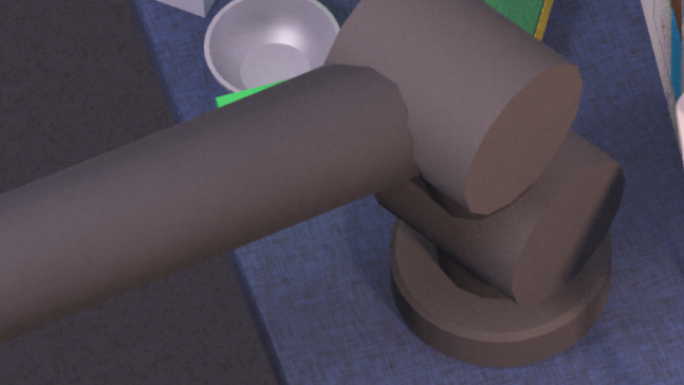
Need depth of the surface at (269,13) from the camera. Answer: 3.77 metres
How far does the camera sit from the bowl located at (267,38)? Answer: 3.78 metres
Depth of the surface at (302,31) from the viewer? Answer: 3.77 metres
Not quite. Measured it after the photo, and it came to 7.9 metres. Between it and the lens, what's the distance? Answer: 7.9 metres
